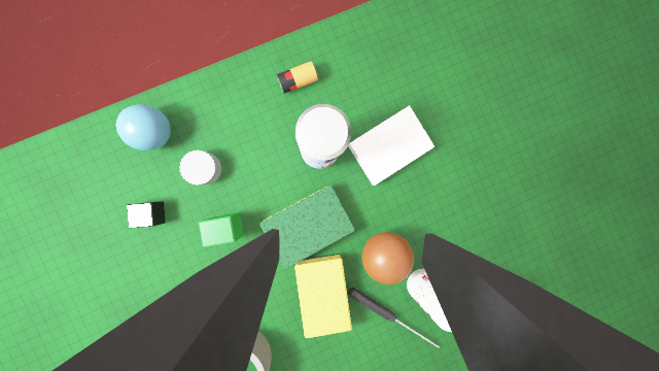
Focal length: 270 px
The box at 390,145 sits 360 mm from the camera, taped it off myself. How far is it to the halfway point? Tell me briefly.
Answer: Going by the figure you gave, it's 180 mm.
